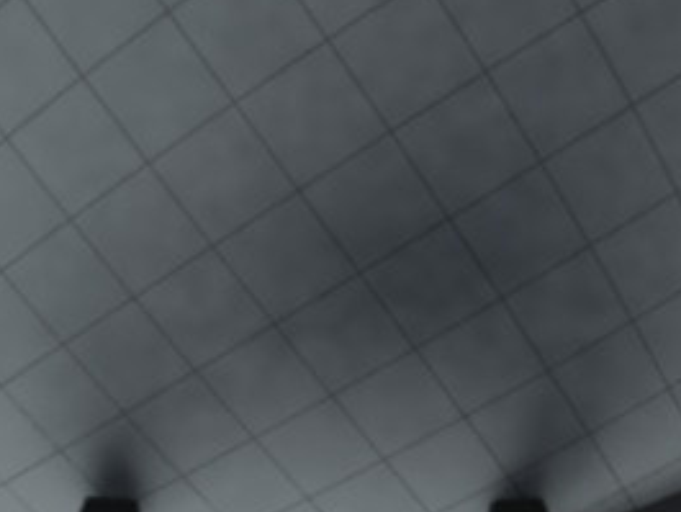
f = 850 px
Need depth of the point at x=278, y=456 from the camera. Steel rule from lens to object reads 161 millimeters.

161 millimeters.

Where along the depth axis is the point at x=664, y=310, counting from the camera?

147 millimeters.

